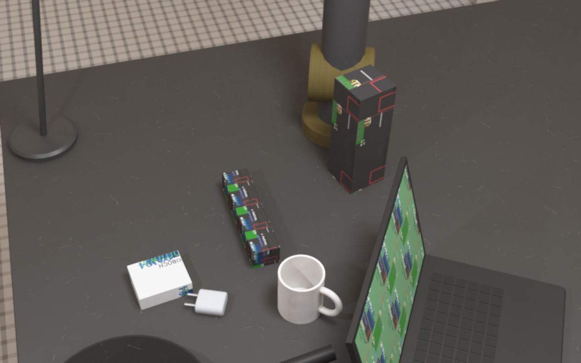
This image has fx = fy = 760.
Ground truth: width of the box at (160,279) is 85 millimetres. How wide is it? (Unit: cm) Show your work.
True size = 8.5 cm, as given
So the width is 8.5 cm.
